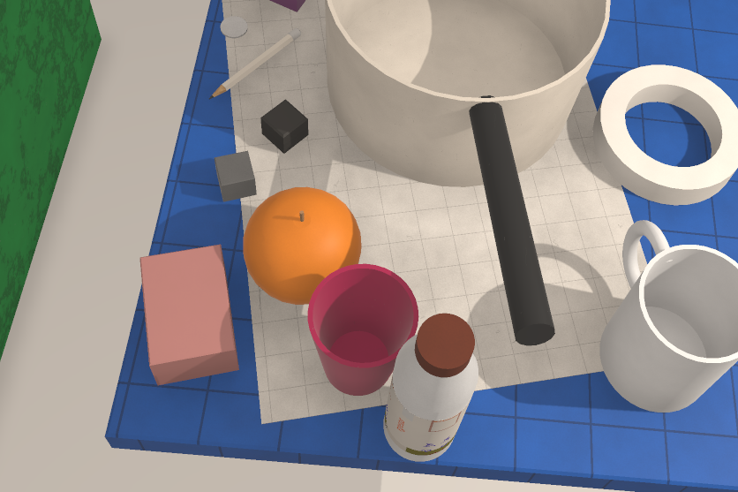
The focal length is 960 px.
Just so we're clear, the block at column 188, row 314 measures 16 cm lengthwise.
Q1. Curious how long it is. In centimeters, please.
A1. 16

